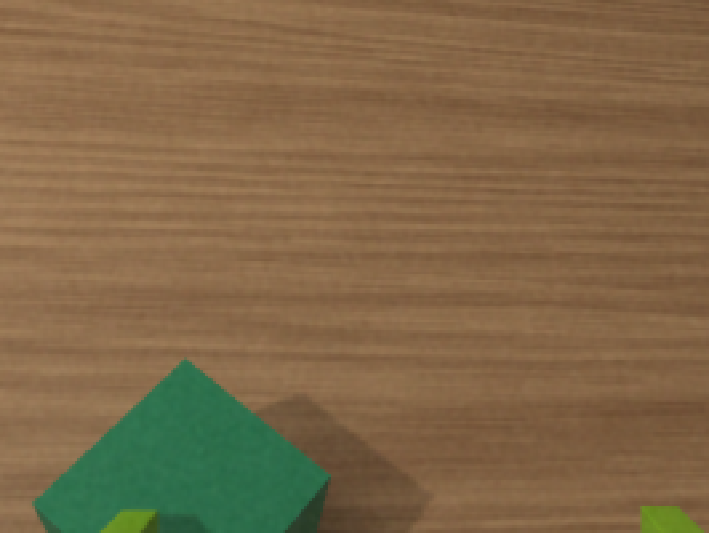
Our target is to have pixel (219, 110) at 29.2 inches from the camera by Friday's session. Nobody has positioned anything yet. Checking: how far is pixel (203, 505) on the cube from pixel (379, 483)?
2.3 inches.

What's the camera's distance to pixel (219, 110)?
11.1 inches.

